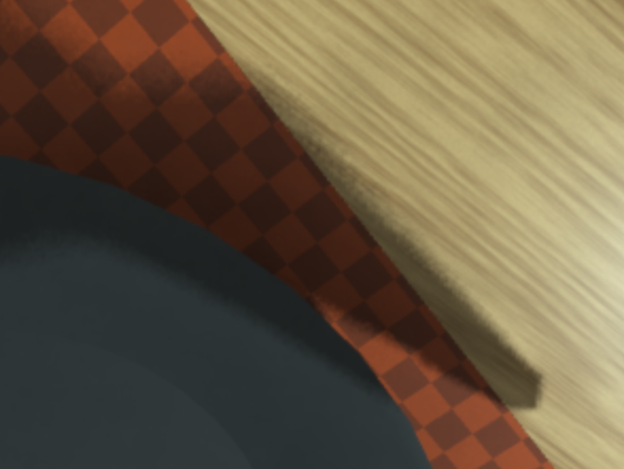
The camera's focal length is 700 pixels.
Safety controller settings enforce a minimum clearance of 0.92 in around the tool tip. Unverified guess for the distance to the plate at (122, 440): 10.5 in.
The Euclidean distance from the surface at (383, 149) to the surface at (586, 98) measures 1.6 in.
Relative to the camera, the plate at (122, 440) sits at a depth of 6.4 in.
